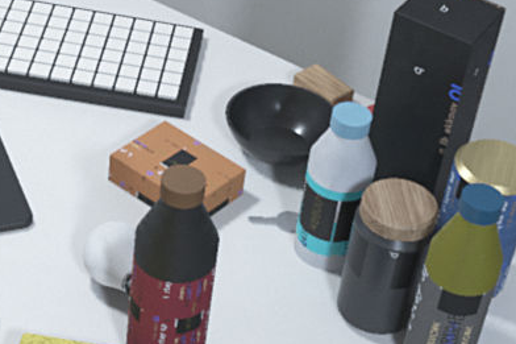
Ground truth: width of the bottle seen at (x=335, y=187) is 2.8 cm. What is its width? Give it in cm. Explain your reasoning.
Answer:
True size = 2.8 cm, as given
So the width is 2.8 cm.
